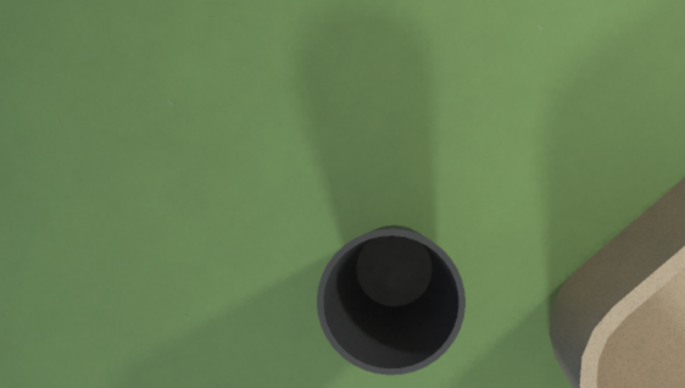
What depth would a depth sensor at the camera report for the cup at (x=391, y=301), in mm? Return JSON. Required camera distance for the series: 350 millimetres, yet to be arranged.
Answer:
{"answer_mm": 490}
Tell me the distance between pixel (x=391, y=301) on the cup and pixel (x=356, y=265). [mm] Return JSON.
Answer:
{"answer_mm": 28}
